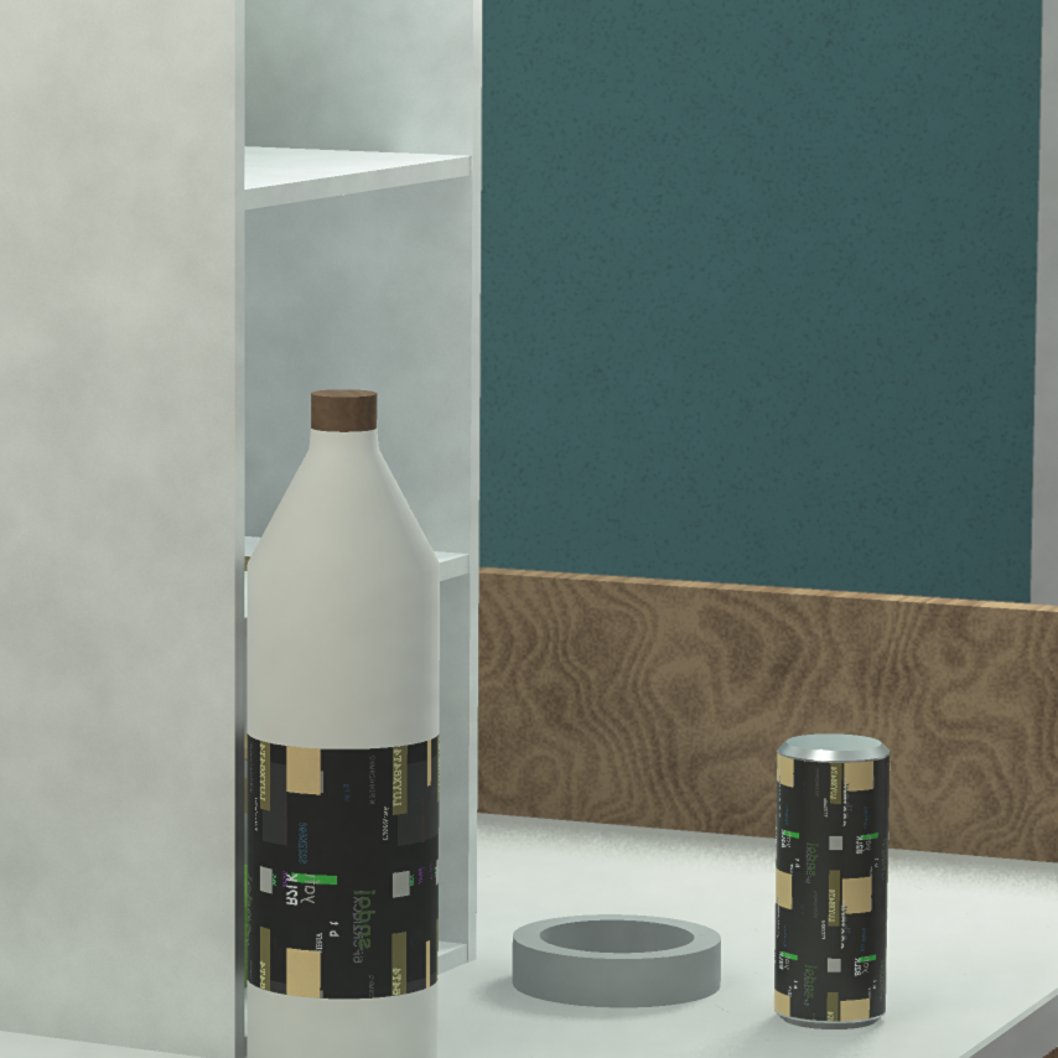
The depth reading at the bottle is 2.53 m.
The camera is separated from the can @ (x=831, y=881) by 2.64 m.
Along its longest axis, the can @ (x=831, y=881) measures 0.14 m.
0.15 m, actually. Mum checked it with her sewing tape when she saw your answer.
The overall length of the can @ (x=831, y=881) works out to 0.15 m.
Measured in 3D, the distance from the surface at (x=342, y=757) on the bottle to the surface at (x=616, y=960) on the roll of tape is 0.26 m.
